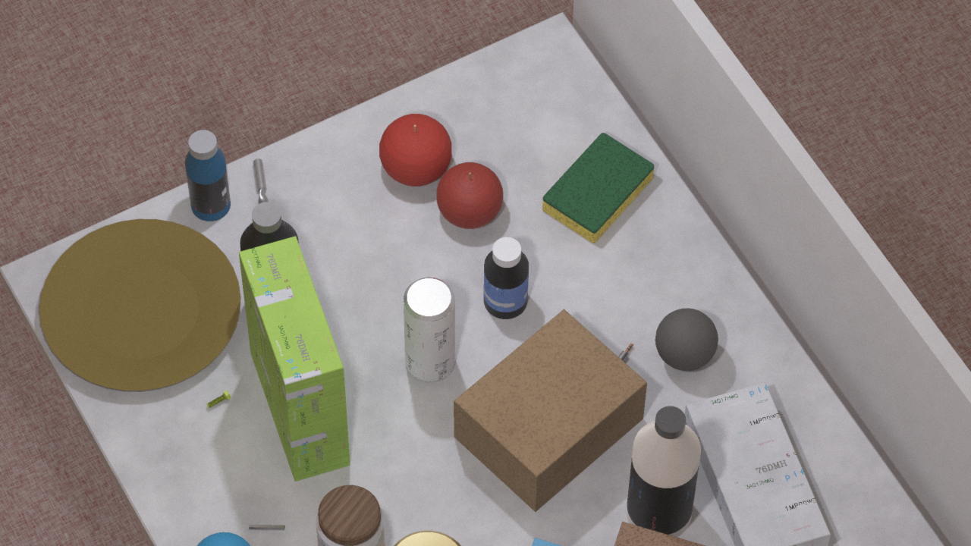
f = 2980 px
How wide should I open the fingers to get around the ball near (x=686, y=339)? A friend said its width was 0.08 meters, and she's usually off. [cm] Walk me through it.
Depth: about 314.0 cm
Opposite edges: (655, 339), (718, 339)
Size in the image = 718 - 655 = 63 px
Actual size = depth * size in the image / focal length = 314.0 * 63 / 2980 = 6.6 cm
